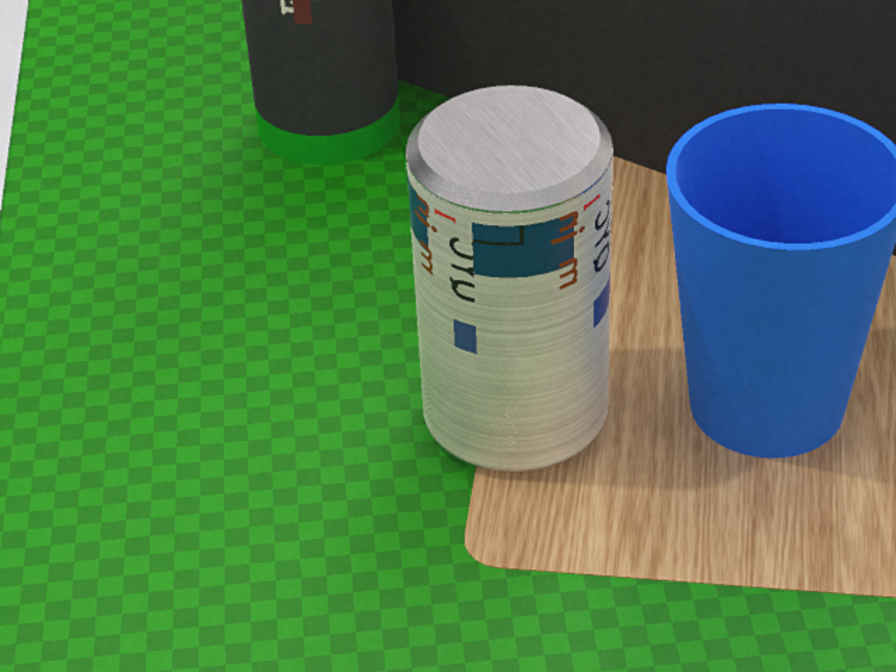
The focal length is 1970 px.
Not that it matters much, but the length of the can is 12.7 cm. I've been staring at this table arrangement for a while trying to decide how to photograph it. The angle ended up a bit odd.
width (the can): 6.1 cm.
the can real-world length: 12.7 cm.
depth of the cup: 60 cm.
